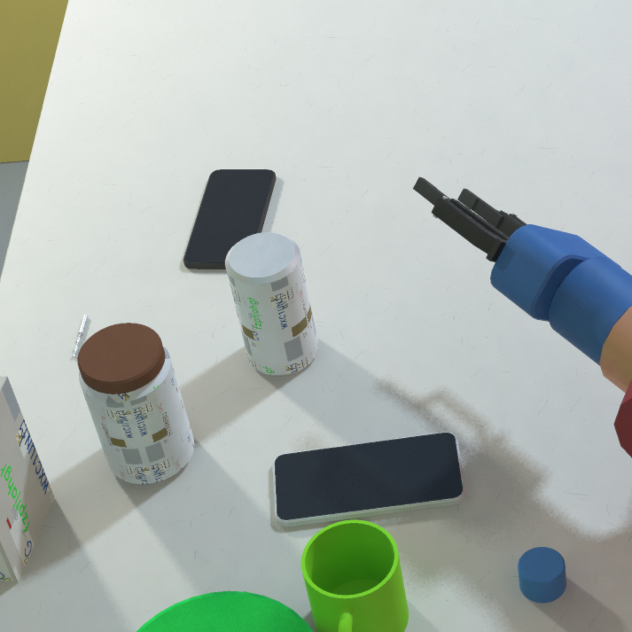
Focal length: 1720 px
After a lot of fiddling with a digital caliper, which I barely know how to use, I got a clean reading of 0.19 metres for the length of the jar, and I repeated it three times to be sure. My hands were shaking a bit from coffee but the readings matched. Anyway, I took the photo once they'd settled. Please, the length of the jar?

0.19 metres

